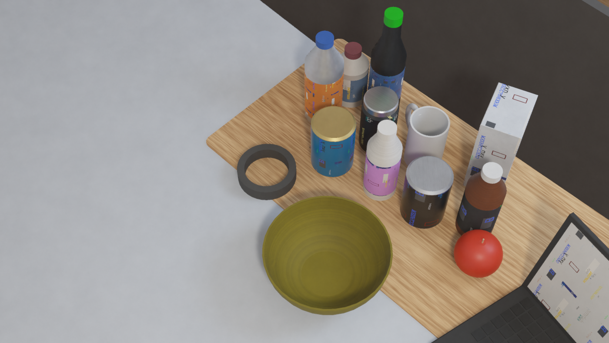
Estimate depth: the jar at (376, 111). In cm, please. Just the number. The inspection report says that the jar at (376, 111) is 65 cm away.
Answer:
65
